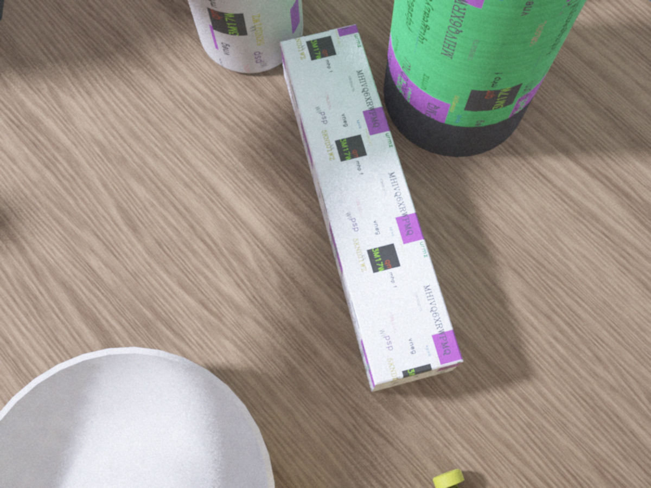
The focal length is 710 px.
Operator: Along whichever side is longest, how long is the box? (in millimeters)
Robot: 202 mm.
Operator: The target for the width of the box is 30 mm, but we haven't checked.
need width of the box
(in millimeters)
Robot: 48 mm.
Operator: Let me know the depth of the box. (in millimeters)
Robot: 374 mm.
